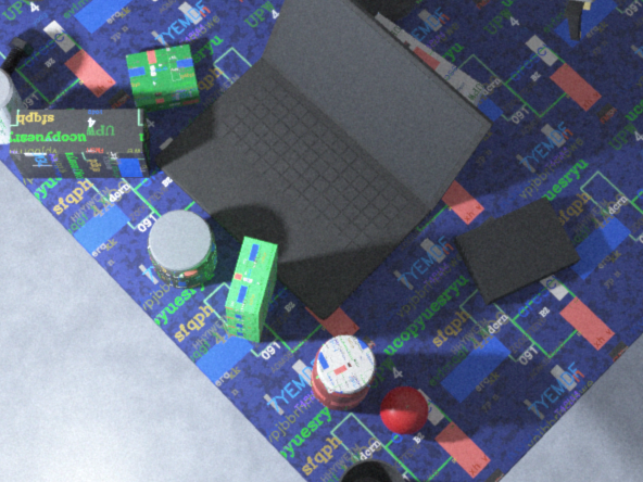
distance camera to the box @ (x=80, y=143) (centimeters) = 162
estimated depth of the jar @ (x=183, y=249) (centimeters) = 159
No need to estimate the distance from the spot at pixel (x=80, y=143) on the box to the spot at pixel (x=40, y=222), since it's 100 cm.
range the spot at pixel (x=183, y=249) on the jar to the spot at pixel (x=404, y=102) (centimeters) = 32
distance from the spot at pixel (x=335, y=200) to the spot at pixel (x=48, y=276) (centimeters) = 102
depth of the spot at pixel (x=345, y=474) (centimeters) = 143
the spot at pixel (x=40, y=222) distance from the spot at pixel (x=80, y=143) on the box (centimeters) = 100
